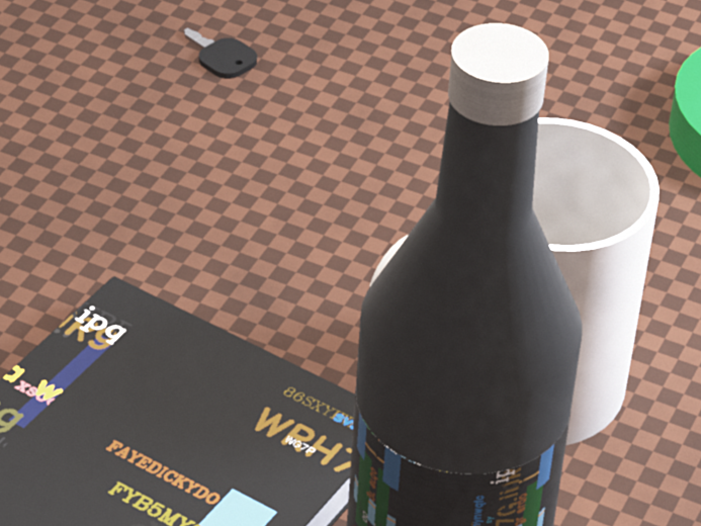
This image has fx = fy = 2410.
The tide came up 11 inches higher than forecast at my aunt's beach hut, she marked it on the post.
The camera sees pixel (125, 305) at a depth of 42 inches.
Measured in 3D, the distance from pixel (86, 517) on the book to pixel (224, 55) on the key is 13.2 inches.
